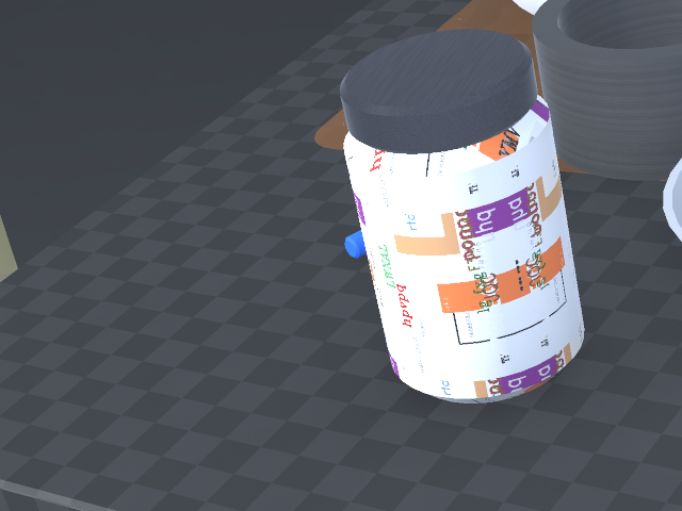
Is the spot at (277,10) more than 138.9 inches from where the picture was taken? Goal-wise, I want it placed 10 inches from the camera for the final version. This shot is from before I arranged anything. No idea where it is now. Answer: Nope.
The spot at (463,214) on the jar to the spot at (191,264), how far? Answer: 7.1 inches.
